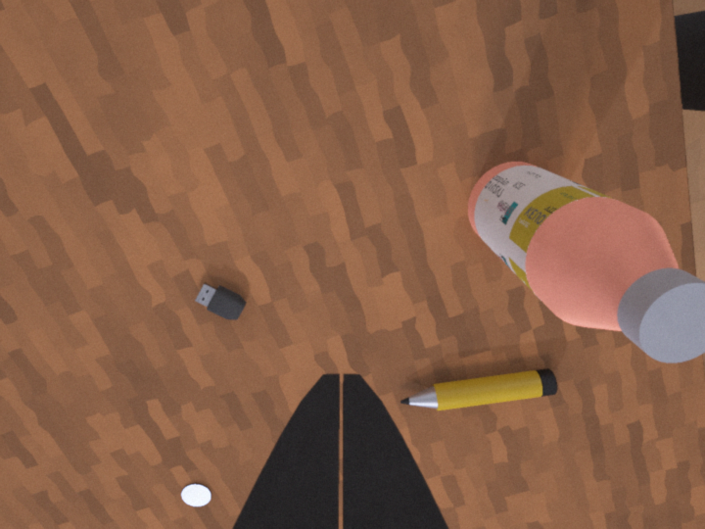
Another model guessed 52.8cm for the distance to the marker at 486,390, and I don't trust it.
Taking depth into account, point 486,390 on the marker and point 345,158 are 19cm apart.
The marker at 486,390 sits 33.9cm from the camera.
